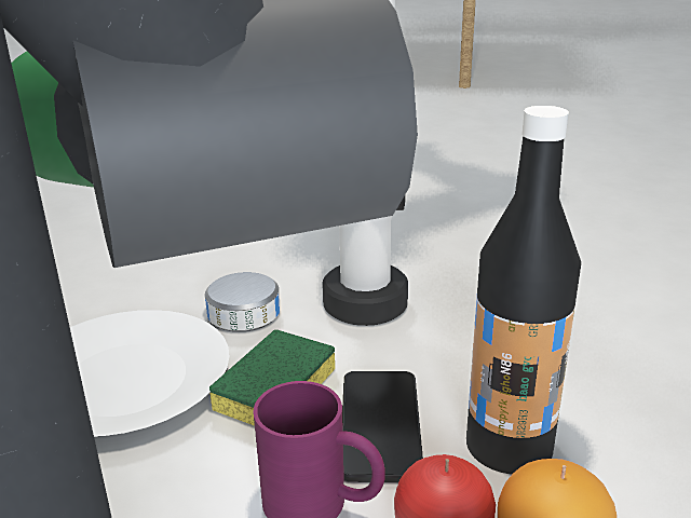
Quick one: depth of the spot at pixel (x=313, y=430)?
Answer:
59.3 centimeters
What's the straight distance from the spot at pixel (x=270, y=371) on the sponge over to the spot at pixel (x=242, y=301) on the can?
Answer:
12.9 centimeters
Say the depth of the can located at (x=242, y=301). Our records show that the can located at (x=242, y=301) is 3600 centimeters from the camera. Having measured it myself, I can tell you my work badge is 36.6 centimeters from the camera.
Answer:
I think there's been a mix-up: it looks like 80.4 centimeters, not 3600 centimeters.
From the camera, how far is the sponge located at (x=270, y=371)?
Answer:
69.8 centimeters
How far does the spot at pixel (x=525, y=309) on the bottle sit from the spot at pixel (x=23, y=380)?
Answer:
39.3 centimeters
